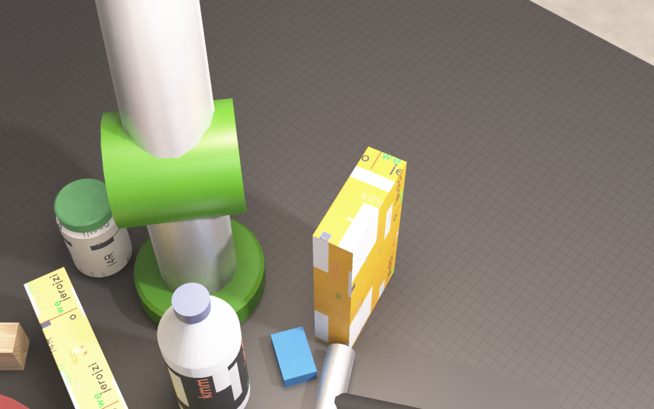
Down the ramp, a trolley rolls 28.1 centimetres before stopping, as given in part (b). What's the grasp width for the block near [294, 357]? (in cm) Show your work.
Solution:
Depth ≈ 86.3 cm
Edges: (277, 361), (310, 351)
Apparent size = sqrt((310 - 277)^2 + (361 - 351)^2) = 34 px
Focal length ≈ 910 px
Actual size = depth * apparent size / focal length = 86.3 * 34 / 910 = 3.2 cm
